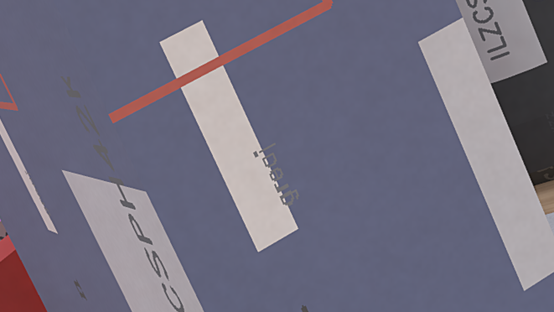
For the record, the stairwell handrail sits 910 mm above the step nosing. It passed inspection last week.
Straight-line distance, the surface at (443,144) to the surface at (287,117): 18 mm.
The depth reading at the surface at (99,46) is 143 mm.
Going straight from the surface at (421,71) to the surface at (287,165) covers 18 mm.
